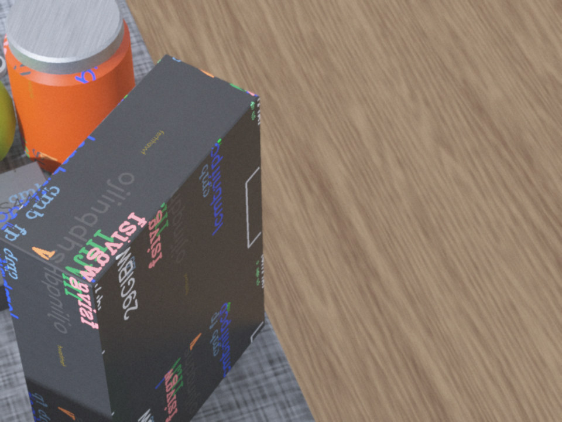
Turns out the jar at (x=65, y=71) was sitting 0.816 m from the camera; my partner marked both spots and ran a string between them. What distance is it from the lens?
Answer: Depth: 0.816 m.
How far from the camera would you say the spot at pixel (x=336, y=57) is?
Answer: 1.73 m.
